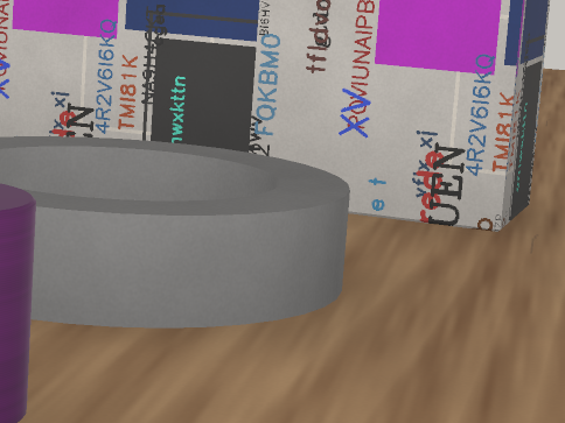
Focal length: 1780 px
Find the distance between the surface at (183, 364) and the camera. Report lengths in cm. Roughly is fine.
34 cm.
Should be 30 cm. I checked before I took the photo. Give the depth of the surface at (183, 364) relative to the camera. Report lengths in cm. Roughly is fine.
30 cm.
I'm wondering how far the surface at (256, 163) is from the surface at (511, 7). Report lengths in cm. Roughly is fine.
9 cm.
